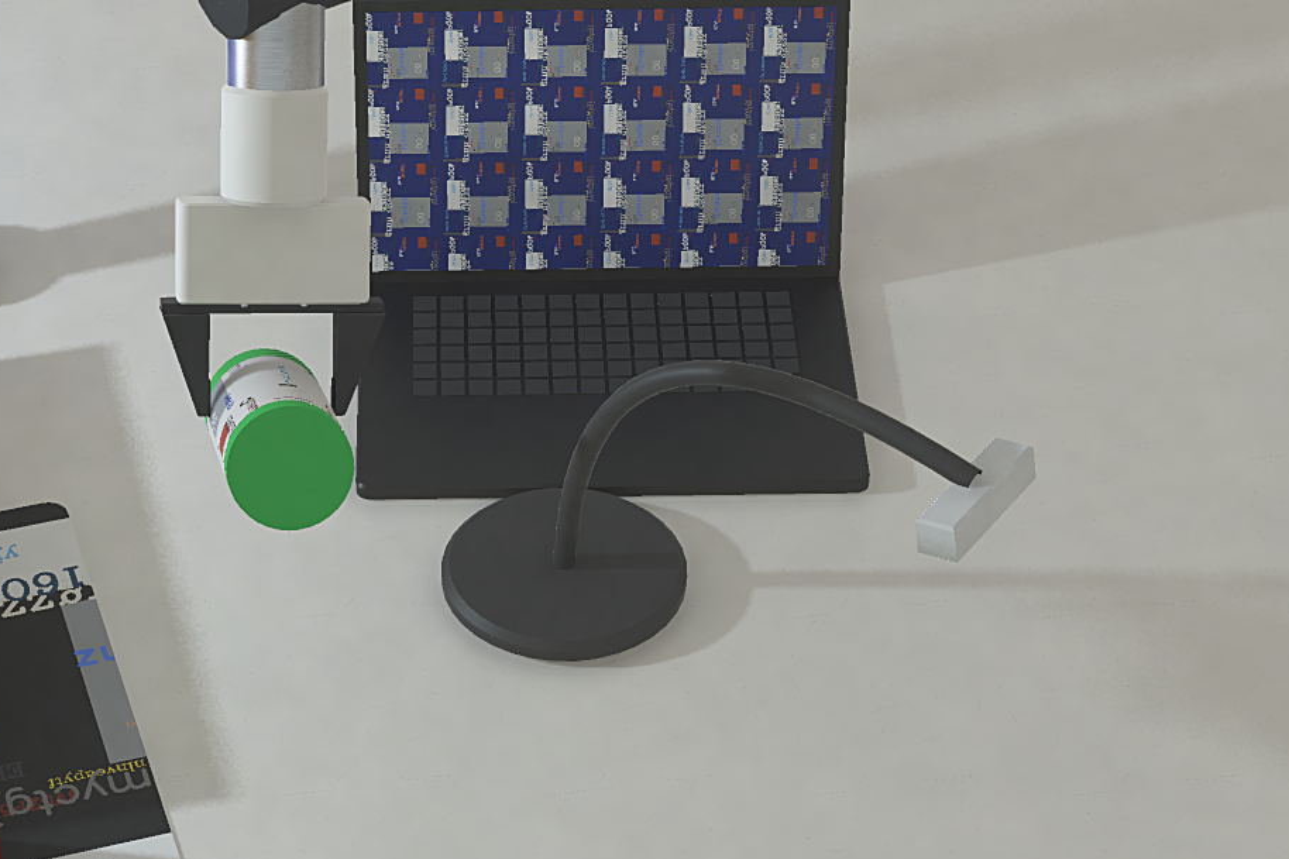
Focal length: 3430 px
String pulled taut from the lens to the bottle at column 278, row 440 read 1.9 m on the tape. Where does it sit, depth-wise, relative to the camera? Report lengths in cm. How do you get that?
Depth = 190.0 cm (as stated)
Answer: 190.0 cm
